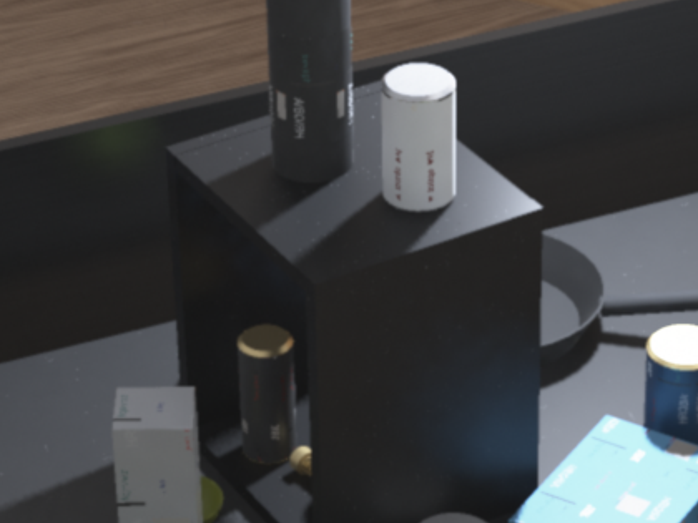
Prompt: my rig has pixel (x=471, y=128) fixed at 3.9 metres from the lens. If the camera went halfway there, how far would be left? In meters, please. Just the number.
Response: 1.95

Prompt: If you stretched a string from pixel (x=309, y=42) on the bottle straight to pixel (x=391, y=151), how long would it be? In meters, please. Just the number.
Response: 0.14

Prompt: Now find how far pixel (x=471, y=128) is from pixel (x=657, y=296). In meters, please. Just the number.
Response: 0.39

